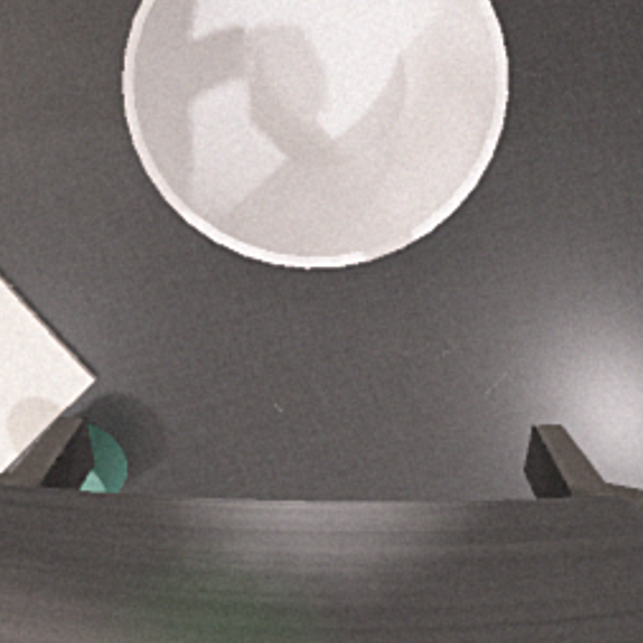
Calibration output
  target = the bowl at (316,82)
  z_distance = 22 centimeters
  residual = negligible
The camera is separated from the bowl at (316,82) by 22 centimeters.
